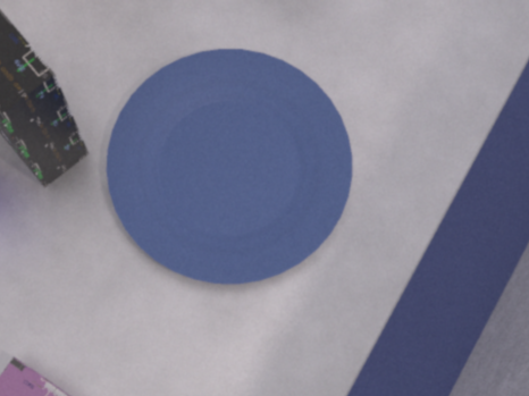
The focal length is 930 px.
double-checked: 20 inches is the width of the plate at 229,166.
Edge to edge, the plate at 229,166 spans 20 inches.
